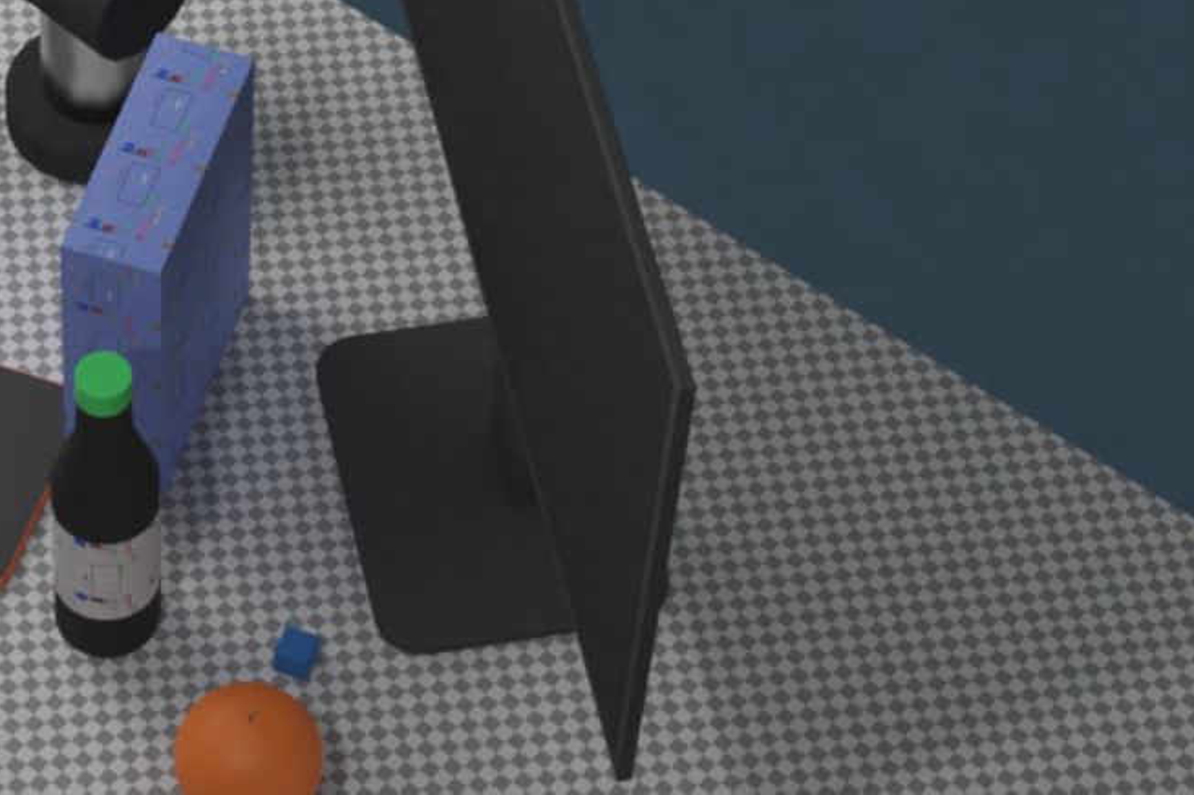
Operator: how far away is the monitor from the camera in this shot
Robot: 220 cm
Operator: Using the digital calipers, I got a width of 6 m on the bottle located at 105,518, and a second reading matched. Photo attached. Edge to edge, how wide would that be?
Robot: Roughly 6 cm. The 6 m figure must have the wrong number or unit.
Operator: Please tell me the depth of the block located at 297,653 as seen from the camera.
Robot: 236 cm
